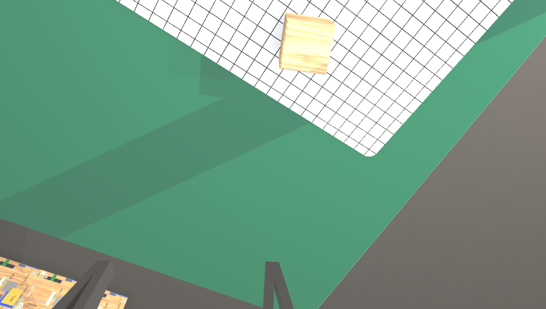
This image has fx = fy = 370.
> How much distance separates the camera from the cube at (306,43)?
294 millimeters
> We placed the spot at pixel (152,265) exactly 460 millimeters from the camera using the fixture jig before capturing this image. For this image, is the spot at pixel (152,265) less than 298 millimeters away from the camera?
no
